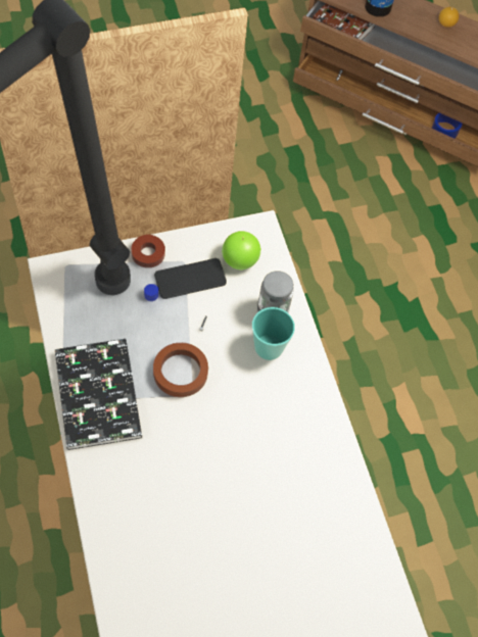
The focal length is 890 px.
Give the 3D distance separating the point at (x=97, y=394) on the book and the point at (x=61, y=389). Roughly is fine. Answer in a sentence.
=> The distance from the point at (x=97, y=394) on the book to the point at (x=61, y=389) is 7 cm.
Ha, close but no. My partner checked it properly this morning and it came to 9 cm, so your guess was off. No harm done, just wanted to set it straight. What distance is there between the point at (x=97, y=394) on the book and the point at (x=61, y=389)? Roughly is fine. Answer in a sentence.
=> Taking depth into account, the point at (x=97, y=394) on the book and the point at (x=61, y=389) are 9 cm apart.
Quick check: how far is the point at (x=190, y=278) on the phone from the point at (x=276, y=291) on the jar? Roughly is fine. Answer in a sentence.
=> In the real scene, the point at (x=190, y=278) on the phone and the point at (x=276, y=291) on the jar are separated by 27 cm, point to point.
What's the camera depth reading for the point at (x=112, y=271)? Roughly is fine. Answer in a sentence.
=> Relative to the camera, the point at (x=112, y=271) sits at a depth of 226 cm.
